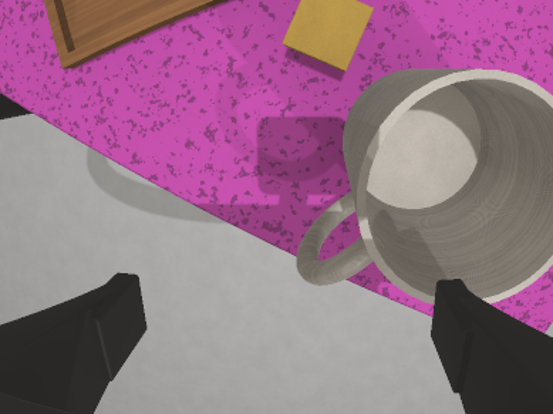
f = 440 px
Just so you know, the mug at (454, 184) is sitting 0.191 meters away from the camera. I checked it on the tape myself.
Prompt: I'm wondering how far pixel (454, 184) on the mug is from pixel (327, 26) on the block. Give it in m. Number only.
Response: 0.093

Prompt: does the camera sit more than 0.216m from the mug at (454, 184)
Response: Nope.

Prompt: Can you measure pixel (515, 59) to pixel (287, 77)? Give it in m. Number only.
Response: 0.106

